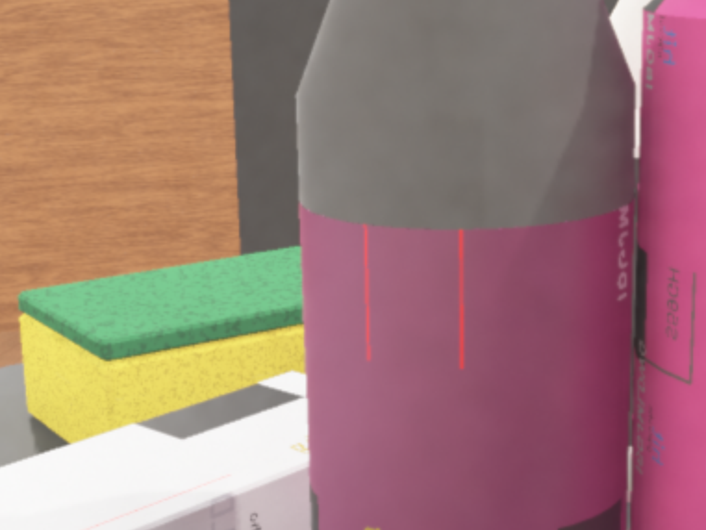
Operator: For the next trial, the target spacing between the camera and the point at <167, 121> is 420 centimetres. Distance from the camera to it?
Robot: About 366.4 centimetres.
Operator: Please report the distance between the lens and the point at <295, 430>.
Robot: About 31.9 centimetres.
